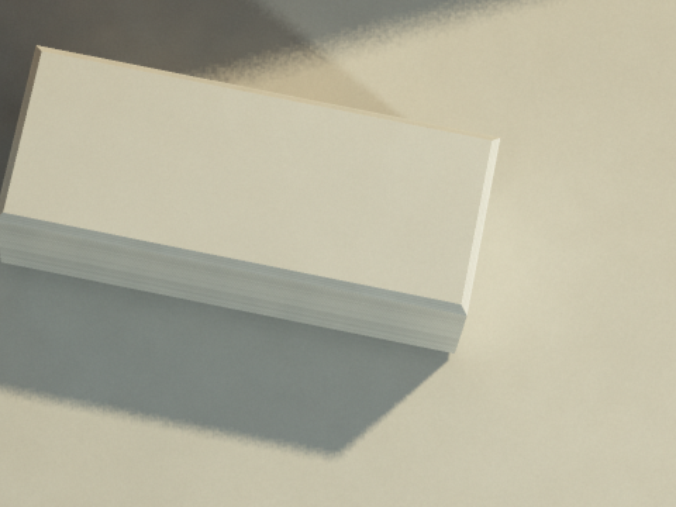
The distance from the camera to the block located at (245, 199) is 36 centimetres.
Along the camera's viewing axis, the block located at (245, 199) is 36 centimetres out.
